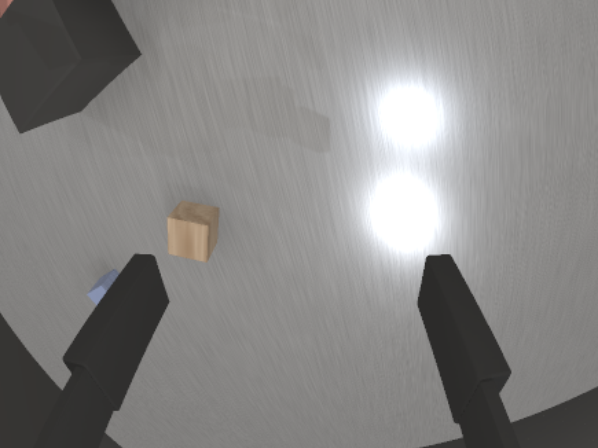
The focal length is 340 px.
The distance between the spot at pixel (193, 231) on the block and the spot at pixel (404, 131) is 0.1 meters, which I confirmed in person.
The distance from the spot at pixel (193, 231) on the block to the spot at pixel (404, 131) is 0.1 meters.
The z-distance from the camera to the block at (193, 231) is 0.142 meters.
